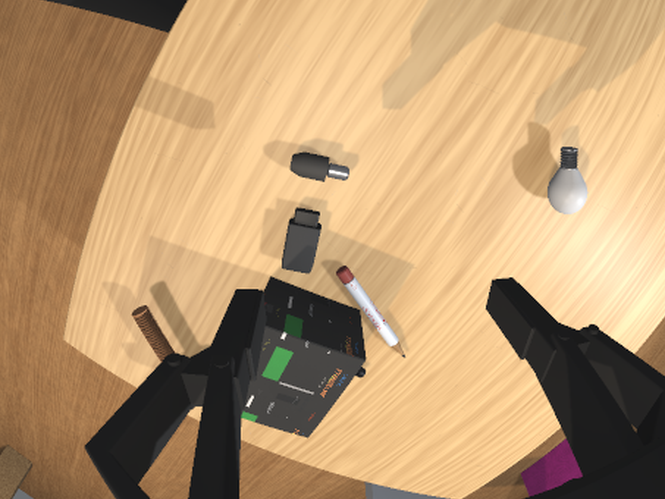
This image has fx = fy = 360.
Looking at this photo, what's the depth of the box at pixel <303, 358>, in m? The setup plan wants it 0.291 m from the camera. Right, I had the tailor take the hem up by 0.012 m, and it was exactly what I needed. 0.224 m.
